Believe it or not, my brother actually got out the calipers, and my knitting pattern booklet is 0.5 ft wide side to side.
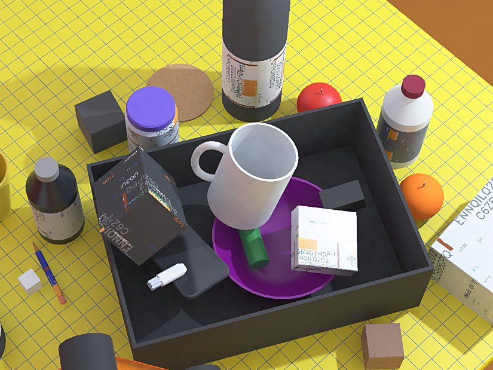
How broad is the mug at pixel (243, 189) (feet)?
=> 0.4 ft
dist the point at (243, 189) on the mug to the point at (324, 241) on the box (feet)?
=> 0.4 ft
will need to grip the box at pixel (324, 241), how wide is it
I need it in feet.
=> 0.3 ft
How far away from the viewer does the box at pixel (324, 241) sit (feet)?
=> 4.6 ft
